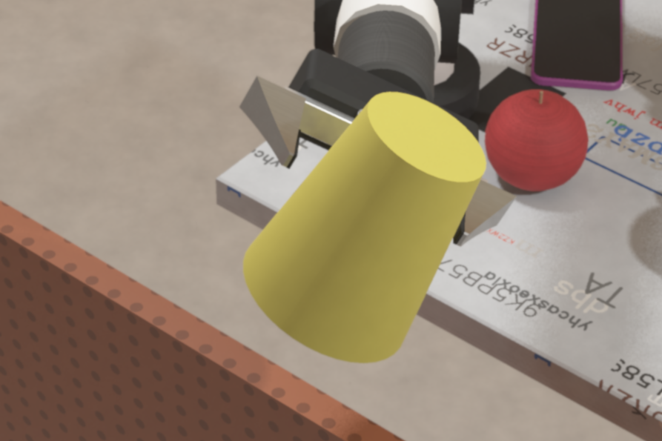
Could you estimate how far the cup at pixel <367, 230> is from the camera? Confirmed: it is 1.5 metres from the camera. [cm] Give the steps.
Distance from the camera ~ 150.0 cm (your figure)
No estimate is needed, so the answer is 150.0 cm.
